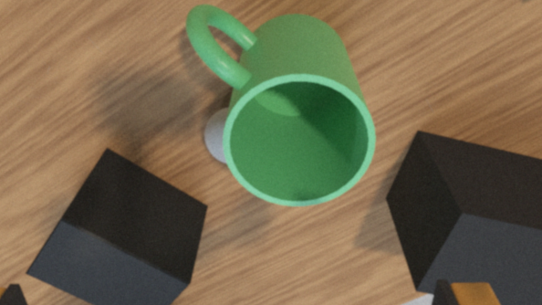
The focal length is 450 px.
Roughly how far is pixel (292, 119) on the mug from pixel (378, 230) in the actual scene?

122 mm

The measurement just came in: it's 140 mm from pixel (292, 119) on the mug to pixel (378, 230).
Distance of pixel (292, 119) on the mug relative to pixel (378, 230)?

140 mm

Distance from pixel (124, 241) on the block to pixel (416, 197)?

206 mm

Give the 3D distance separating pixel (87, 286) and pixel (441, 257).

239 mm

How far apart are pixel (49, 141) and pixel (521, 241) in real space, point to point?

345 mm

